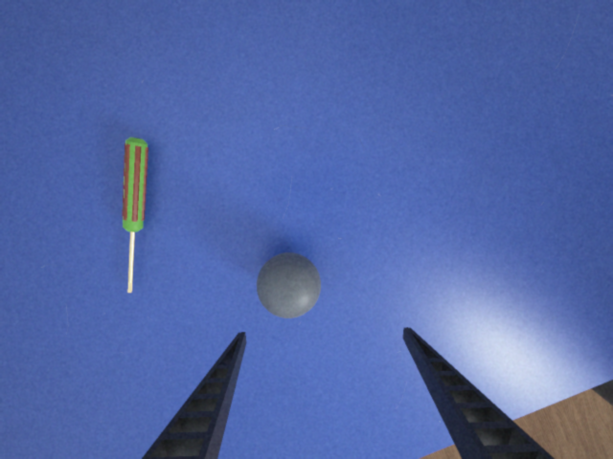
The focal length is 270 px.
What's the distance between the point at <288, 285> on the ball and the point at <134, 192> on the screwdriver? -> Approx. 0.136m.
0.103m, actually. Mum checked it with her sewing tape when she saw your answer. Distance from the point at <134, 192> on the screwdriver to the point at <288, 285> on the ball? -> 0.103m.
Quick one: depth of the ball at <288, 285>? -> Approx. 0.145m.
